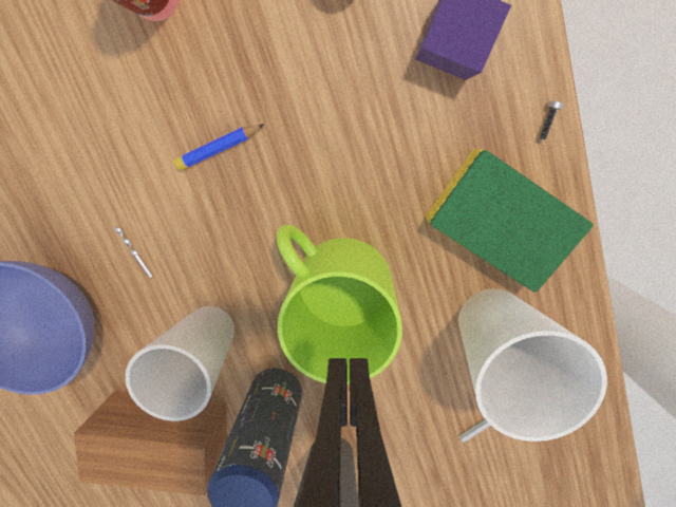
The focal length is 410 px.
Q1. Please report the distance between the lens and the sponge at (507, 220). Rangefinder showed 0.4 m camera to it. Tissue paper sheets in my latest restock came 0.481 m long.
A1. 0.4 m

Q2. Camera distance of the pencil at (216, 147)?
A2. 0.42 m

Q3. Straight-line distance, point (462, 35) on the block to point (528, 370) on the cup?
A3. 0.328 m

